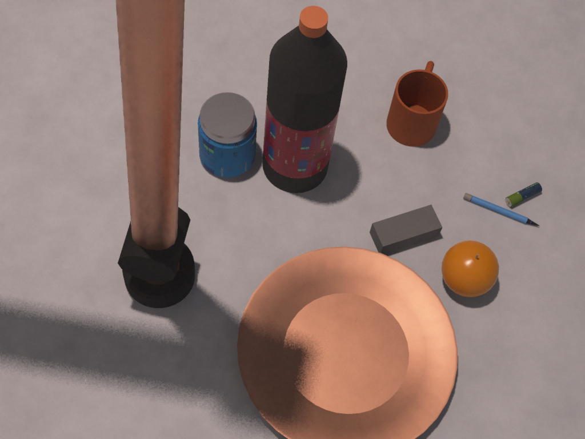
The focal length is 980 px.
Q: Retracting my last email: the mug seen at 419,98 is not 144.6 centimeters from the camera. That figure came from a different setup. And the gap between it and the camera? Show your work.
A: Actual size ≈ 11.7 cm
Endpoints: (402, 144), (432, 61)
Apparent size = sqrt((432 - 402)^2 + (144 - 61)^2) = 88 px
Depth = focal length * actual size / apparent size = 980 * 11.7 / 88 = 130.3 cm
